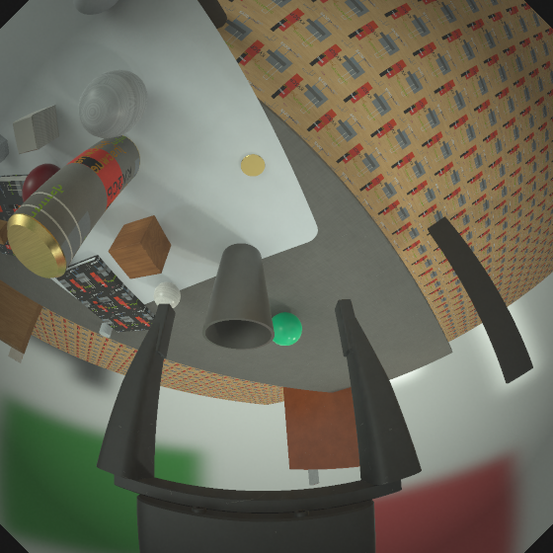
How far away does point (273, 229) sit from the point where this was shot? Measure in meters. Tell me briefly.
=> Maybe 0.255 metres.
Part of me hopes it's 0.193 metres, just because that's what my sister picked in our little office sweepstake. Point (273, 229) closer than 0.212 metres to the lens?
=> No
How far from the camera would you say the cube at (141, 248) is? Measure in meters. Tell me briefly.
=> Somewhere near 0.2 metres.
